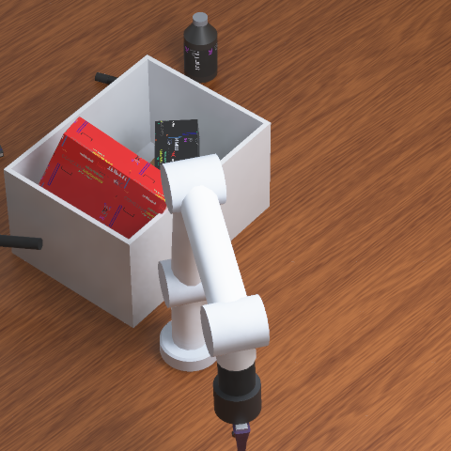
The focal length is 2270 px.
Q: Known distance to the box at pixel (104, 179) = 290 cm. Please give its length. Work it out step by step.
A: Depth = 290.0 cm, as given
Opposite edges: (56, 149), (162, 213)
Span in pixels = √((162 − 56)² + (213 − 149)²) = 124 px
Physical span = depth × span in pixels / focal length = 290.0 × 124 / 2270 = 15.8 cm
